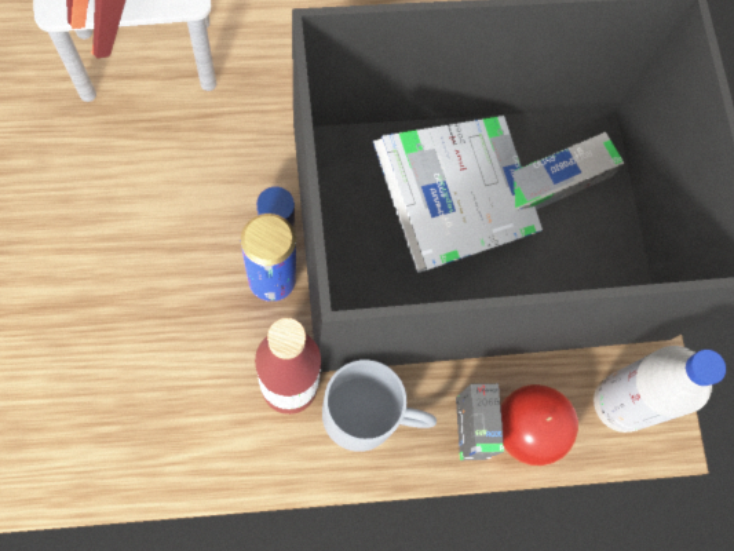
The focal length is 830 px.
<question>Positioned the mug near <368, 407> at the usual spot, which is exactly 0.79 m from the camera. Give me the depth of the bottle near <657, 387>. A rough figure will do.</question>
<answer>0.68 m.</answer>
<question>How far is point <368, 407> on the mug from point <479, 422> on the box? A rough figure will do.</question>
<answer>0.12 m.</answer>
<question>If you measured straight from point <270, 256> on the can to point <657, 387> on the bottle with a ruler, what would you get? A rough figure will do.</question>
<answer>0.34 m.</answer>
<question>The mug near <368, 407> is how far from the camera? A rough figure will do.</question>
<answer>0.79 m.</answer>
